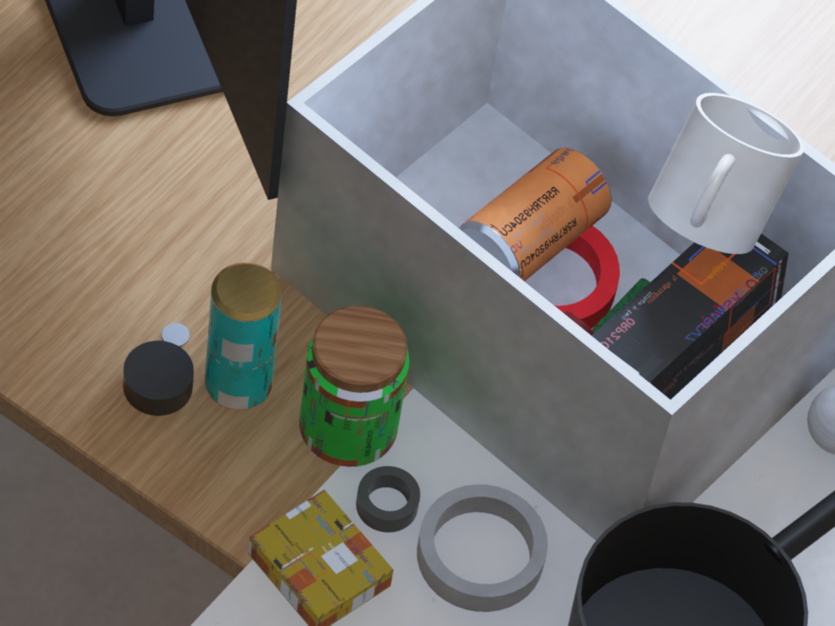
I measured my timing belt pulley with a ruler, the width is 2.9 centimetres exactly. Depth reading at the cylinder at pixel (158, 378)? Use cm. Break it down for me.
Real span ≈ 5.4 cm
Edge pixels: (123, 378), (193, 378)
Span in the image = 193 - 123 = 70 px
Focal length ≈ 3150 px
Depth = focal length · real span / span in the image = 3150 · 5.4 / 70 = 243.0 cm
